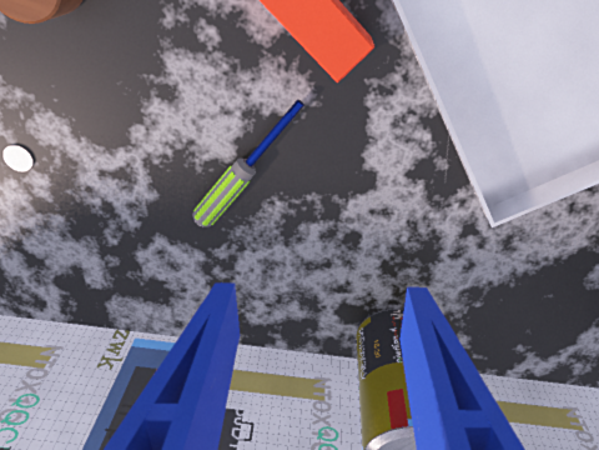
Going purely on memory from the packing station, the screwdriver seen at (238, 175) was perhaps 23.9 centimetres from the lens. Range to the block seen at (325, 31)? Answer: ~26.6 centimetres
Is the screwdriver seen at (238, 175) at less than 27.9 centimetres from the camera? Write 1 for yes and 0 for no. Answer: 0
